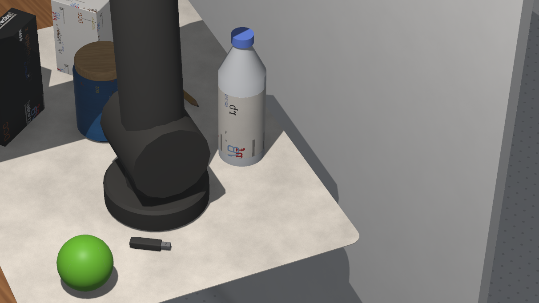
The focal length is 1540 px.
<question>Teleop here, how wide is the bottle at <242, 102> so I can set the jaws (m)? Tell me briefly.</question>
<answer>0.06 metres</answer>
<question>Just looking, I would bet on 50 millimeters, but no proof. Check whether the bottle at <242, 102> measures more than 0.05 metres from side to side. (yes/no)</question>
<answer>yes</answer>
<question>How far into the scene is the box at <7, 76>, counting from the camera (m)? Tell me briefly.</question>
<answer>2.1 metres, roughly.</answer>
